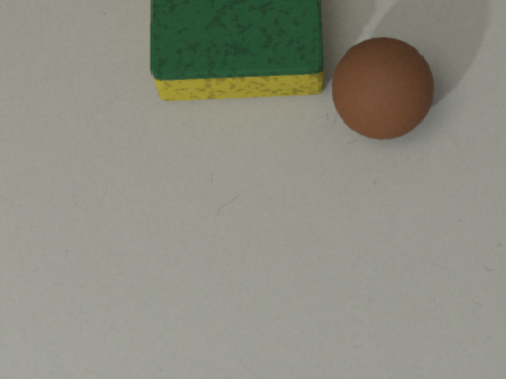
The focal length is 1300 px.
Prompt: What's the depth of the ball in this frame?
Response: I'd estimate 48.5 centimetres.

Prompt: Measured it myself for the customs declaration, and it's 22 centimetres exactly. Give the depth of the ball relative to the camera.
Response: It's 22 centimetres away.

